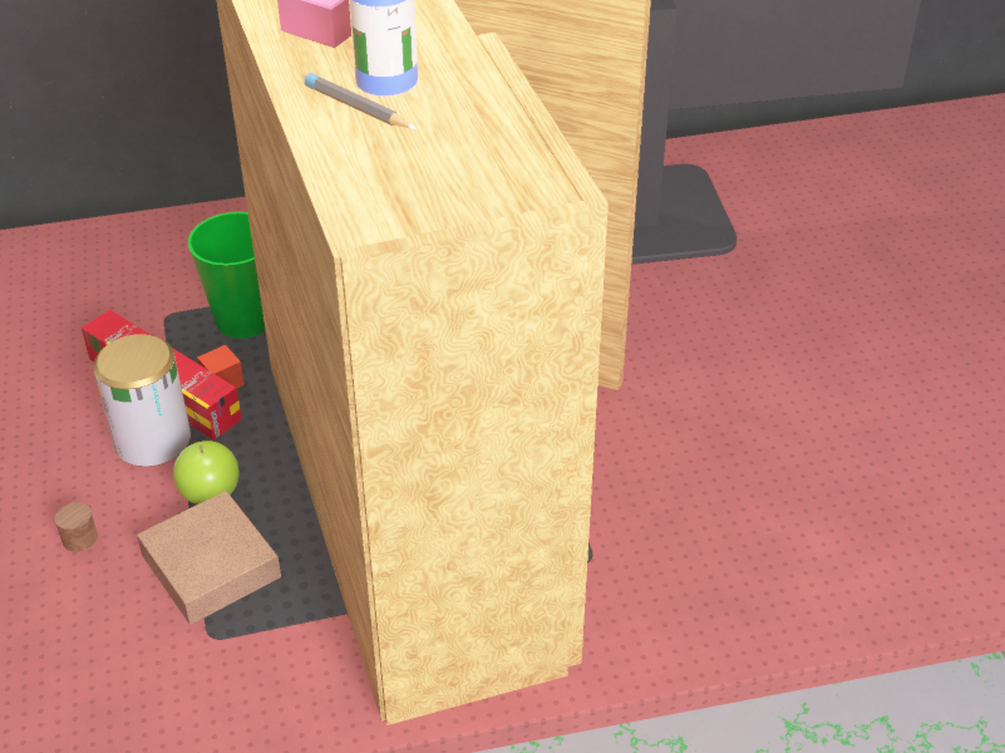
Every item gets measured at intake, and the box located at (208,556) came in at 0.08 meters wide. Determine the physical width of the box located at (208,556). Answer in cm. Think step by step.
Actual size ≈ 8.0 cm (from the question)
No estimate is needed, so the answer is 8.0 cm.
